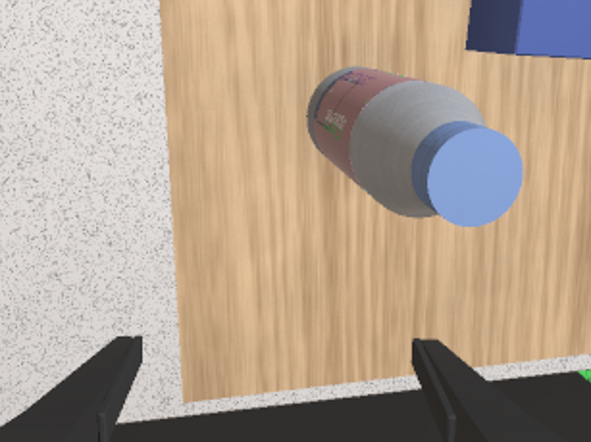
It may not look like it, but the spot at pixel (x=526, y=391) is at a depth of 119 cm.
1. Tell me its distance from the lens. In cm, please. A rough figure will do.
119 cm
